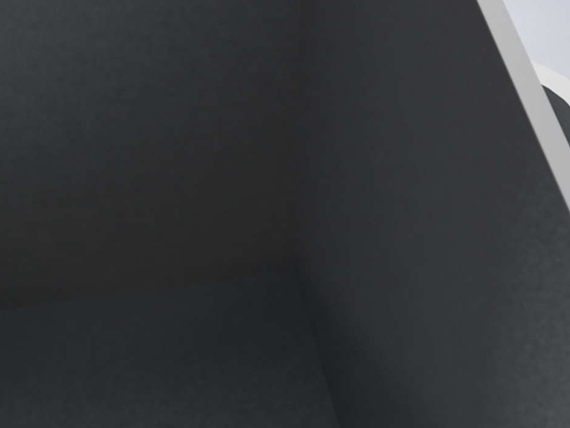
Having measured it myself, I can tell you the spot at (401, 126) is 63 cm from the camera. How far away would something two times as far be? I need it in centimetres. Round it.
It works out to 126 cm.

